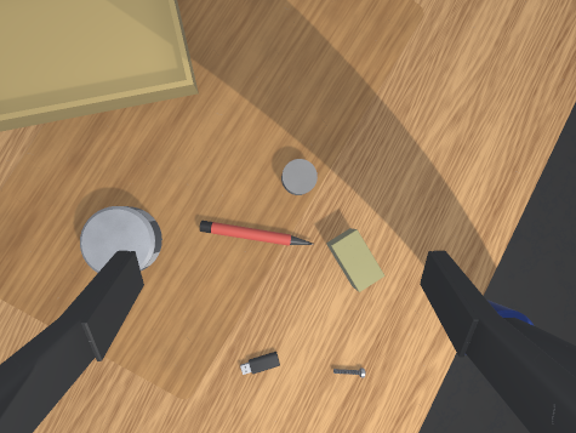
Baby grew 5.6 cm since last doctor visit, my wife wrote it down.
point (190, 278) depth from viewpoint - 42.4 cm
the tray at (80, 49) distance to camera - 41.2 cm
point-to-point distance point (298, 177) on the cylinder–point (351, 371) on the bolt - 26.5 cm
